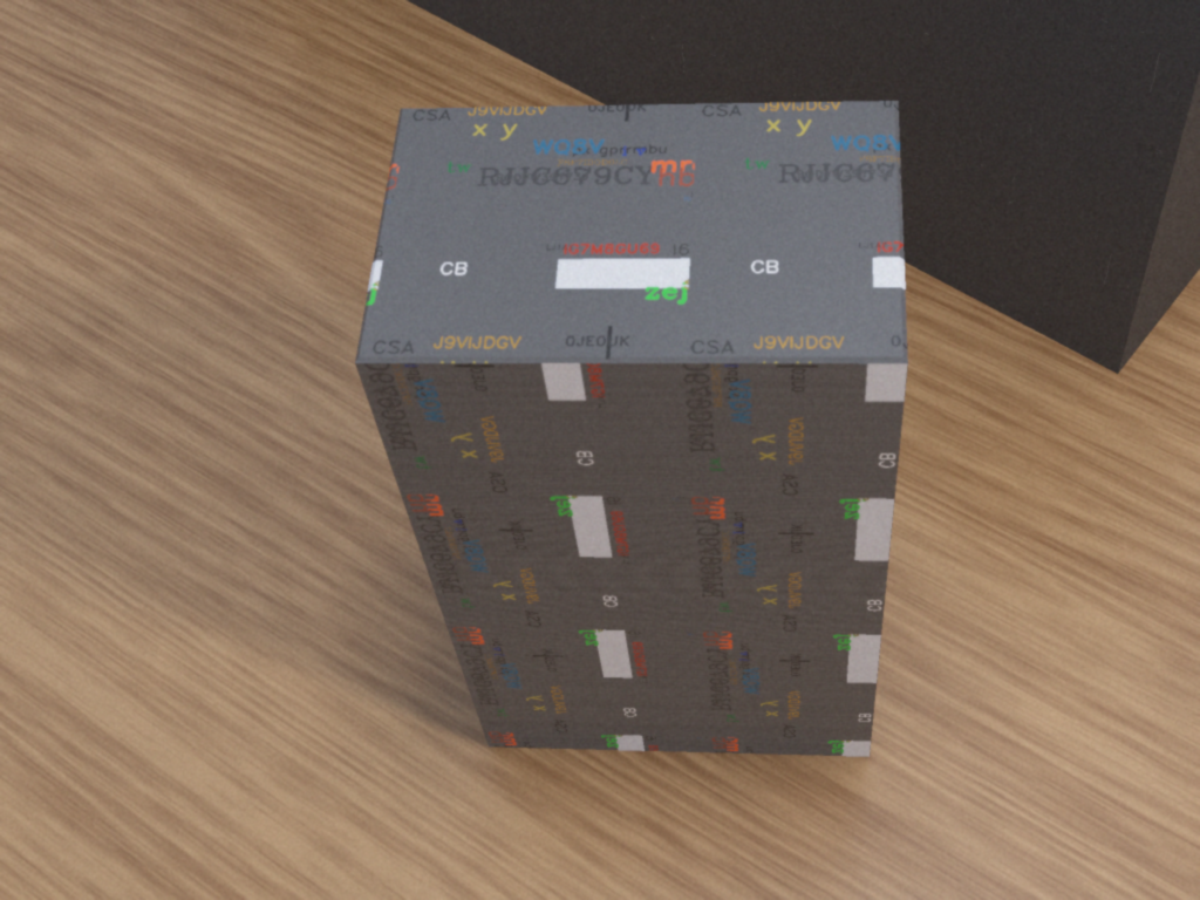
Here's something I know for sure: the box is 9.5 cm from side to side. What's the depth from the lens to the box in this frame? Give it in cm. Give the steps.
Real size ≈ 9.5 cm (given)
Edges: (379, 428), (900, 428)
Size in pixels = 900 − 379 = 521 px
Focal length ≈ 1730 px
Depth = focal length × real size / size in pixels = 1730 × 9.5 / 521 = 31.5 cm
